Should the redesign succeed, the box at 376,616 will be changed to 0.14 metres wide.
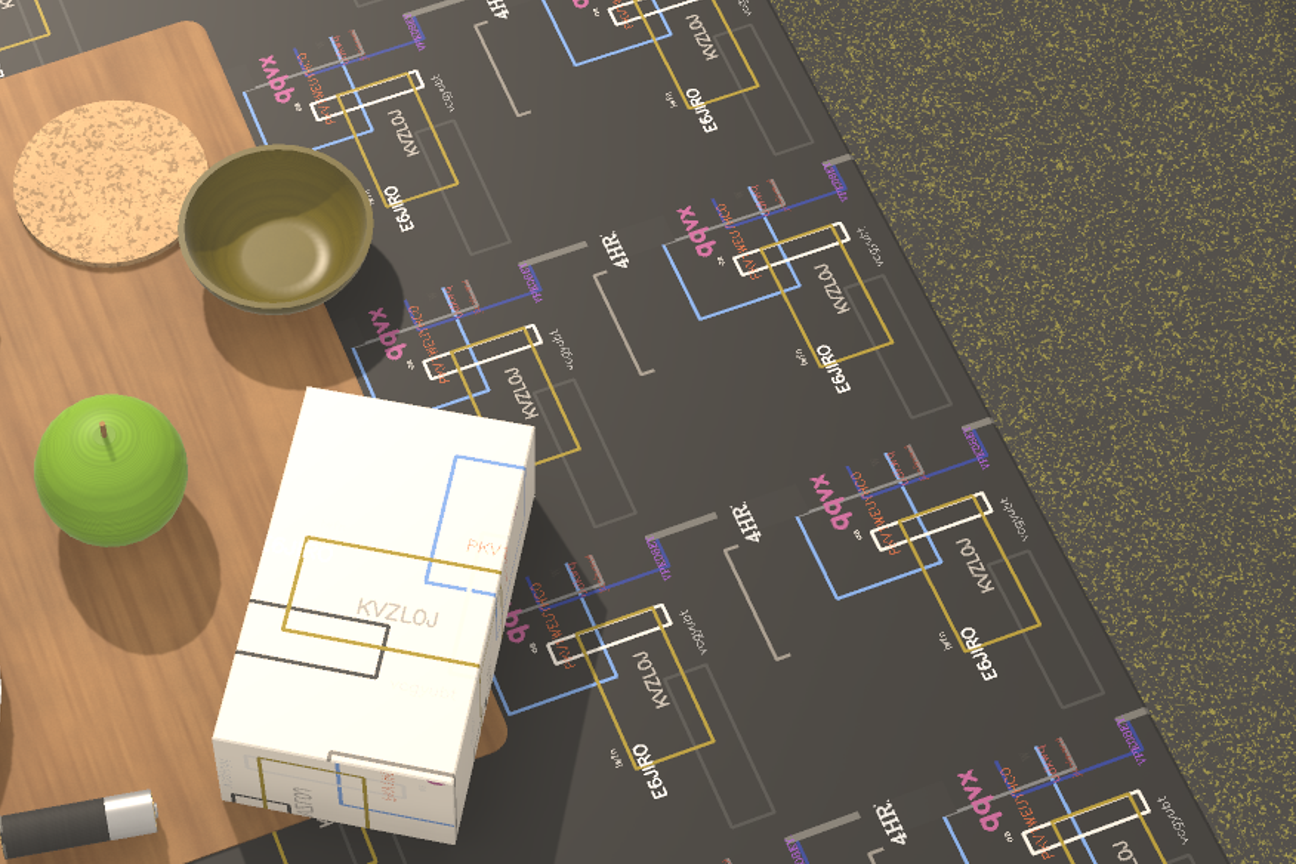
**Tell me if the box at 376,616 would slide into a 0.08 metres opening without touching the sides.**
Nope

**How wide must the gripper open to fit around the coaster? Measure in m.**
Roughly 0.08 metres

